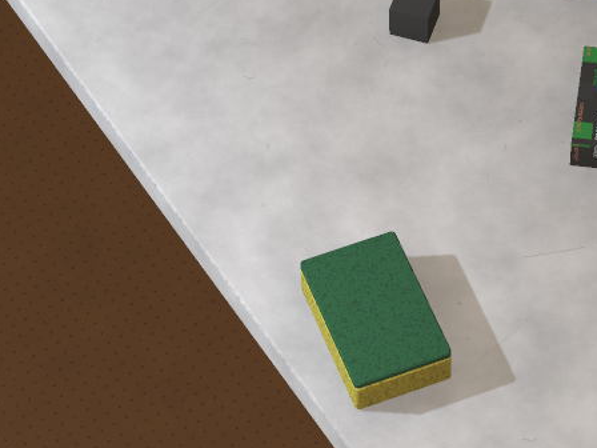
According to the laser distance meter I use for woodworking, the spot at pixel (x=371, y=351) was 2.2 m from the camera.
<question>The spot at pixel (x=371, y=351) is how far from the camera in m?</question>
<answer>2.2</answer>
